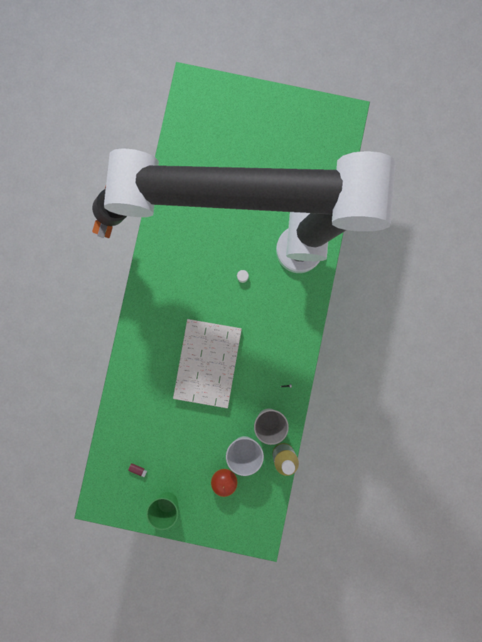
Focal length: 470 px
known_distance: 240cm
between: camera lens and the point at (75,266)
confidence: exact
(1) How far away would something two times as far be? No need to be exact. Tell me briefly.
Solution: That would be 480cm.
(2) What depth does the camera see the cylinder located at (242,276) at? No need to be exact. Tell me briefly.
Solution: The camera is 154cm from the cylinder located at (242,276).
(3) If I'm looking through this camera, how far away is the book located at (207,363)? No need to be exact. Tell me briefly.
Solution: The depth is 153cm.
